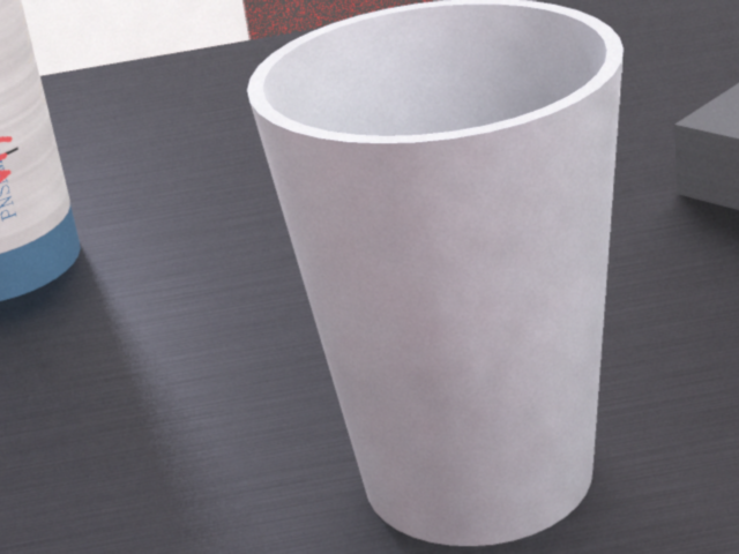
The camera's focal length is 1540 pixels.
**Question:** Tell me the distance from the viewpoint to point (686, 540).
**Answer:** Roughly 32cm.

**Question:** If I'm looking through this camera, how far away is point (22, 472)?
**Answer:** Roughly 37.1cm.

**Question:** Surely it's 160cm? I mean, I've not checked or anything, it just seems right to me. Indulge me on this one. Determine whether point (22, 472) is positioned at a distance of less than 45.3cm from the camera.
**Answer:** Yes.

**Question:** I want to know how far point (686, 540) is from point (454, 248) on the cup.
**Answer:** Roughly 8.6cm.

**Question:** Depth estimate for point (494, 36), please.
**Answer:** Roughly 33cm.

